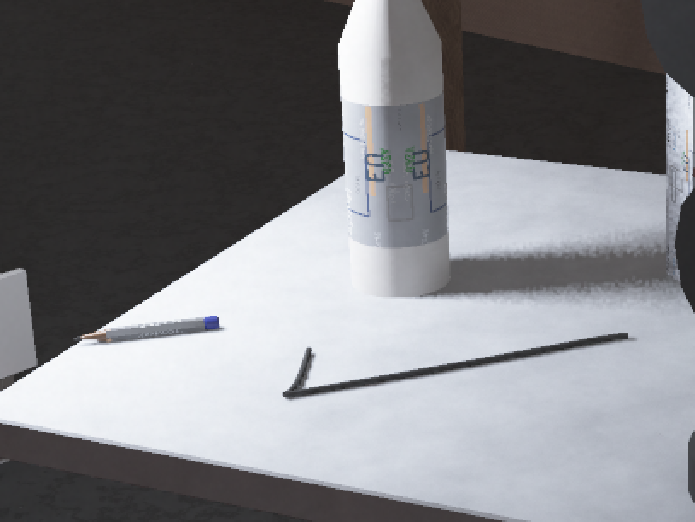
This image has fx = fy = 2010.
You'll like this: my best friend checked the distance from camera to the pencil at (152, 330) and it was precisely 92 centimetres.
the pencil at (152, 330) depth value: 92 centimetres
